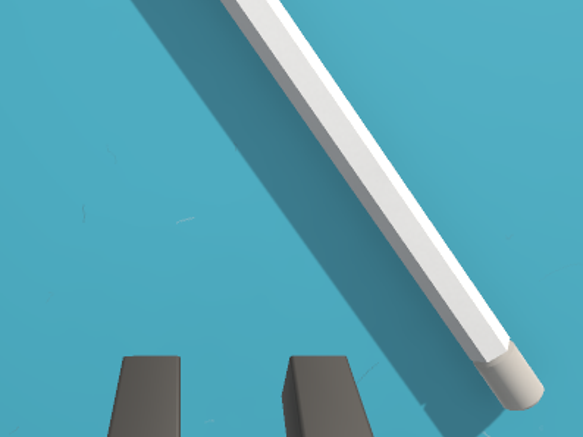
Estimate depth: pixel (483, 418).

15.4 cm

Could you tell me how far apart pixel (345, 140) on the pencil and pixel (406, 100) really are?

1.7 cm

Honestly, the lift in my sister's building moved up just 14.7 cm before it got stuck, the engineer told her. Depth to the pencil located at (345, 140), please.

13.1 cm

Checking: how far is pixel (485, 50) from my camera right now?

13.8 cm

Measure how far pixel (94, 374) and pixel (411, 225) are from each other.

7.4 cm

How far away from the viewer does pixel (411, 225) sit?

13.6 cm

